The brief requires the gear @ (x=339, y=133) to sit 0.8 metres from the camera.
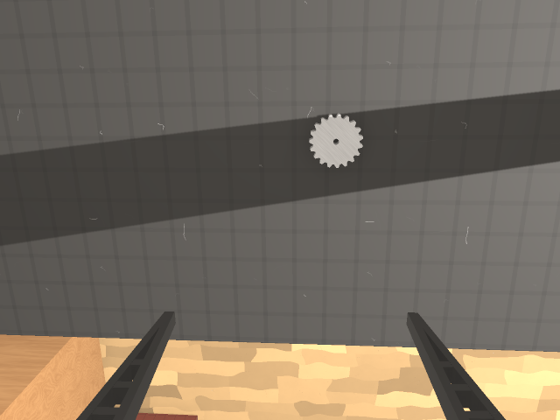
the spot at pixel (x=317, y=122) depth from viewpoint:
0.403 metres.
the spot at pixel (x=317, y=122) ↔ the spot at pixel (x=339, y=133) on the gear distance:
0.024 metres.
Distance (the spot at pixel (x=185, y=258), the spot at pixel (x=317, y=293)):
0.139 metres.
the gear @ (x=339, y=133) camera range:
0.394 metres.
